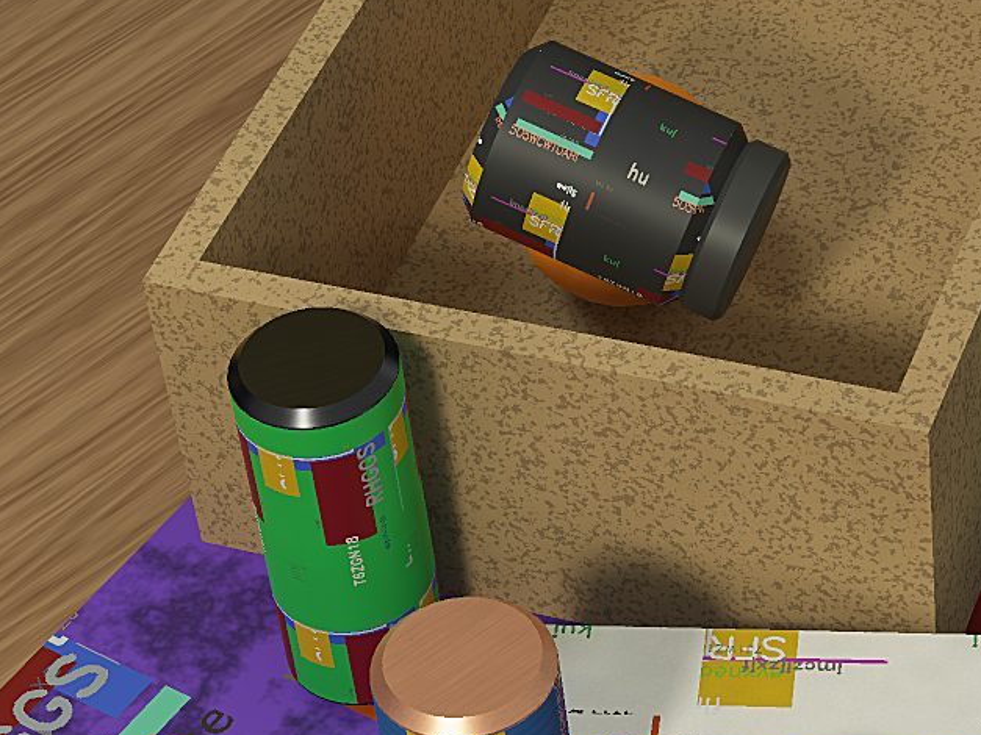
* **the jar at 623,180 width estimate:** 6.5cm
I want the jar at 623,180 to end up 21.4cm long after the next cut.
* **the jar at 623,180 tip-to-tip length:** 9.7cm
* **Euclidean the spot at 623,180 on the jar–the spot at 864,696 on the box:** 18.8cm
